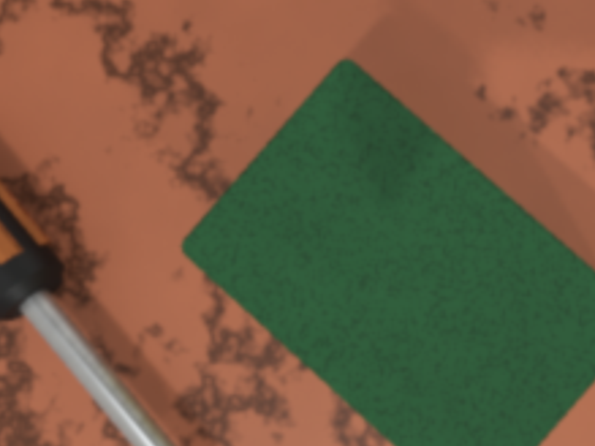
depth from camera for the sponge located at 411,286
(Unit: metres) Around 0.213 m.
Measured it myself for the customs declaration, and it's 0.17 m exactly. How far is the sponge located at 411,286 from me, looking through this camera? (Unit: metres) 0.17 m.
